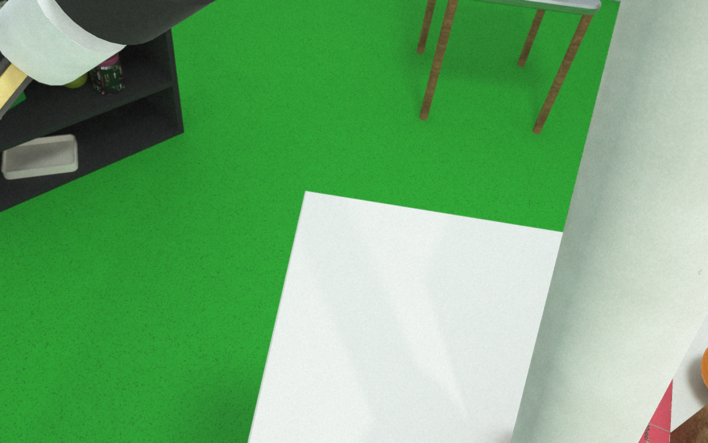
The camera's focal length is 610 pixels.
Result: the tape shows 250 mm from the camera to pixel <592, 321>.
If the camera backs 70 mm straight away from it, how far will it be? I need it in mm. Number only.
320

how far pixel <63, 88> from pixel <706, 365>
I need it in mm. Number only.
2037

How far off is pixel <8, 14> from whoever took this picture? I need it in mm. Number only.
393

